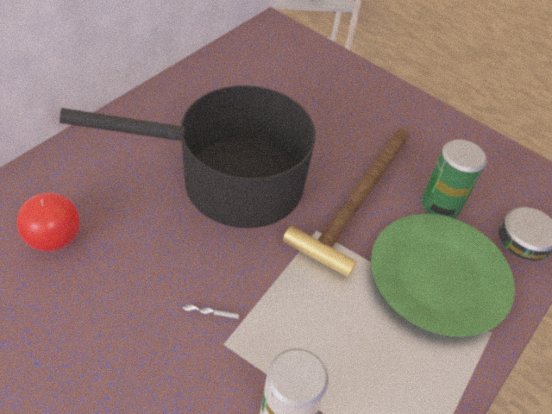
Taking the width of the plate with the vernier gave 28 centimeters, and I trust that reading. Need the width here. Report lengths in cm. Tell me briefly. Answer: 28 cm wide.
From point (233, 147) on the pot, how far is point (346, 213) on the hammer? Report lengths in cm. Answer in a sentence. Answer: It comes to 30.9 cm.
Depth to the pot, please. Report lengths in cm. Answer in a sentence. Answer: That's 133 cm.
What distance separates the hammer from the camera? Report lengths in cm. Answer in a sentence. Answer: The depth is 120 cm.
